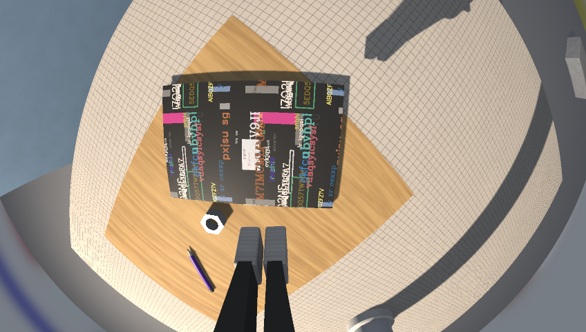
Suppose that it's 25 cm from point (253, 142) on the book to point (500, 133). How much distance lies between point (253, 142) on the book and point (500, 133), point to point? 25 cm
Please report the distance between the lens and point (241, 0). 12.3 cm
